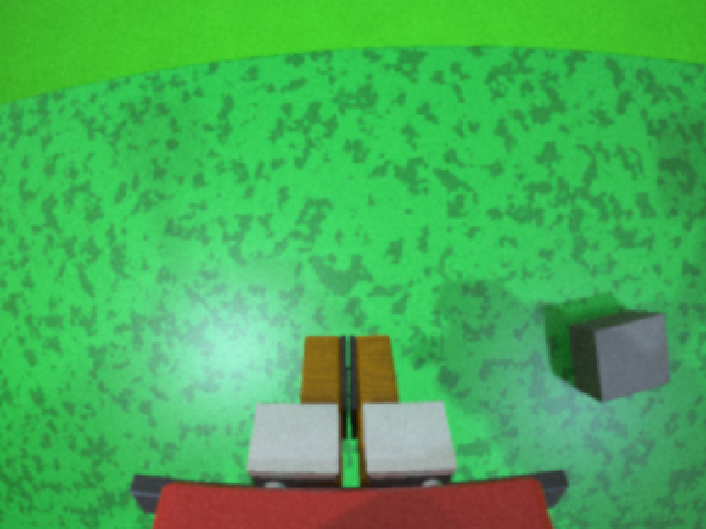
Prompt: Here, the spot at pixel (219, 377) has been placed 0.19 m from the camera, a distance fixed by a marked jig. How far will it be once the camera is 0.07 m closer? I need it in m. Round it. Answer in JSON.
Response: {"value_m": 0.12}

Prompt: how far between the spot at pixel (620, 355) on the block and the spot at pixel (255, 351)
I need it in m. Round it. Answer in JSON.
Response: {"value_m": 0.14}

